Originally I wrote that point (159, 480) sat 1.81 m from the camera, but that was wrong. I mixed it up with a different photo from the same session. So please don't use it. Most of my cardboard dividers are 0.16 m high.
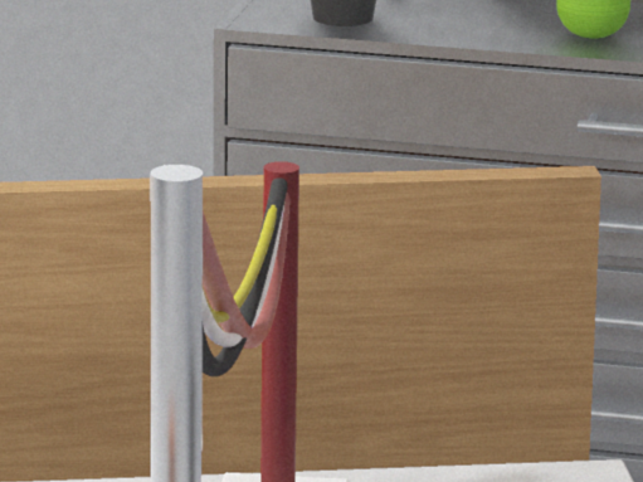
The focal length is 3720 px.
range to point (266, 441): 2 m
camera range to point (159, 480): 1.57 m
